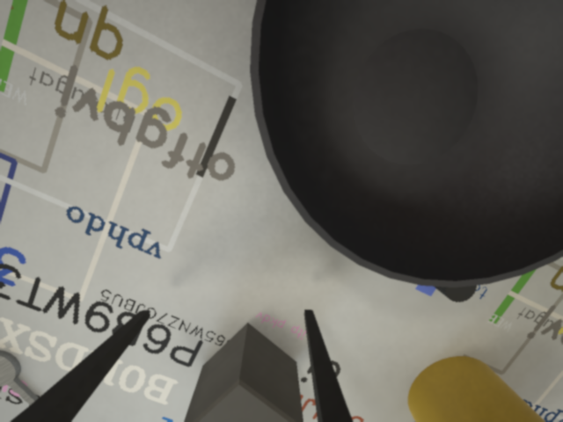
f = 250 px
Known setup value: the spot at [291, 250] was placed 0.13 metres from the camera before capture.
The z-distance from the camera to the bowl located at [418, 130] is 0.116 metres.
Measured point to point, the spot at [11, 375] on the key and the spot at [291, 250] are 0.169 metres apart.
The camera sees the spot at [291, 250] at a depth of 0.13 metres.
